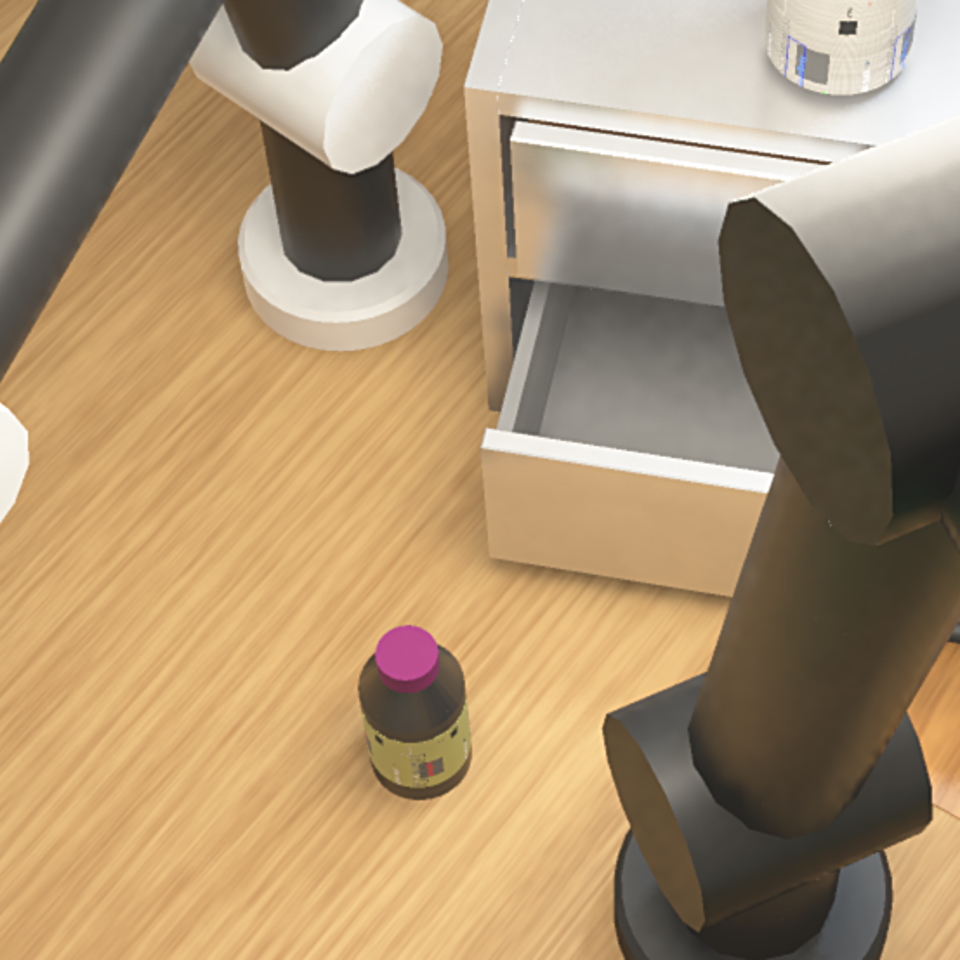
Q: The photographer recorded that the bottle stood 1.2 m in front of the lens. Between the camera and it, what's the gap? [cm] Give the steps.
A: Depth = 120.0 cm (your figure)
There's nothing to calculate: the depth is 120.0 cm.
